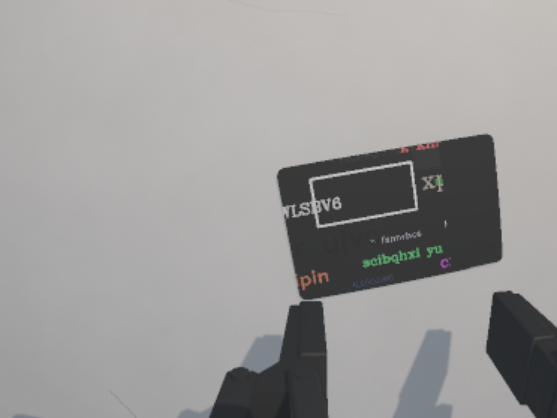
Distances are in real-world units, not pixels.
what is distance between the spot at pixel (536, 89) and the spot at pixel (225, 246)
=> 14 cm
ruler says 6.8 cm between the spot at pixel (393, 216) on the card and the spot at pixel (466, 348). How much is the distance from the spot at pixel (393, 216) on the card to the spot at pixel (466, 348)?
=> 6.8 cm
